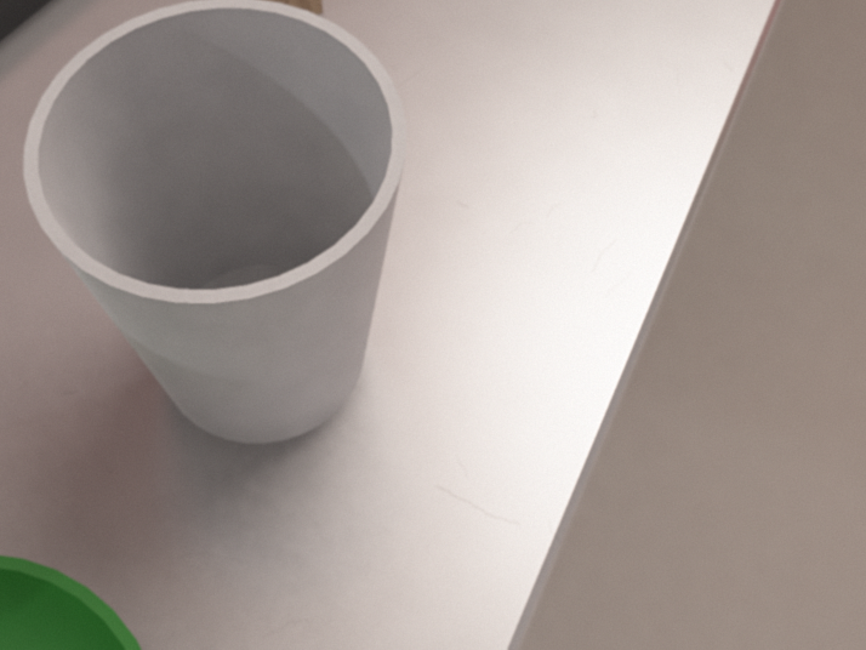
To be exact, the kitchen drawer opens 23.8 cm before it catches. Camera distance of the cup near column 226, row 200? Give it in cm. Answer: 32.8
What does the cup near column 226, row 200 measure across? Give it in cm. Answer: 7.7
